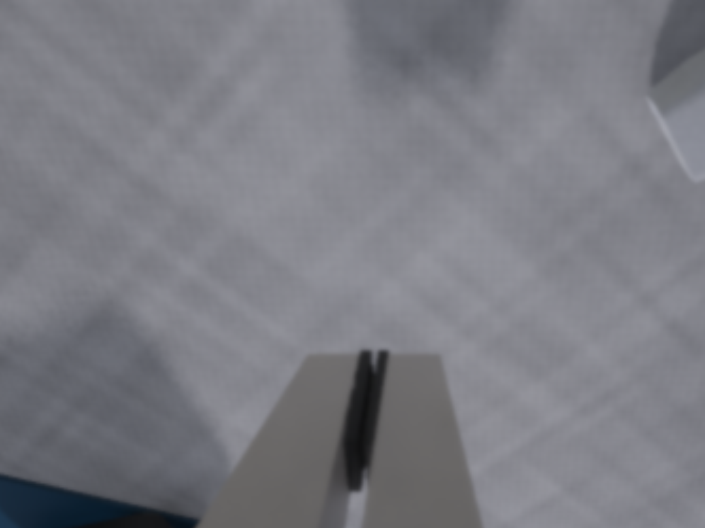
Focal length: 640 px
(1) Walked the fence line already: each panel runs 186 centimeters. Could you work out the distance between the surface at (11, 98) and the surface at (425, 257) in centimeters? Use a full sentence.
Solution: As the crow flies, the surface at (11, 98) to the surface at (425, 257) is 5.9 centimeters.
